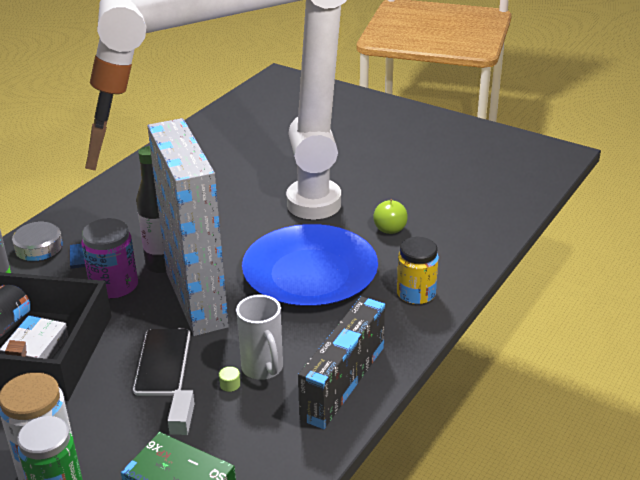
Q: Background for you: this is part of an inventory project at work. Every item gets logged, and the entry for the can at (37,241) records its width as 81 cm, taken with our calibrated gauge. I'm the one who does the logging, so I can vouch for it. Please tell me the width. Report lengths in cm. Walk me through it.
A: 81 cm can't be right, so I'll go by the picture.
Depth ~ 173.9 cm
Endpoints: (14, 246), (60, 236)
Span in the image = sqrt((60 - 14)**2 + (246 - 236)**2) = 47 px
Focal length ~ 970 px
True span = depth * span in the image / focal length = 173.9 * 47 / 970 = 8.4 cm
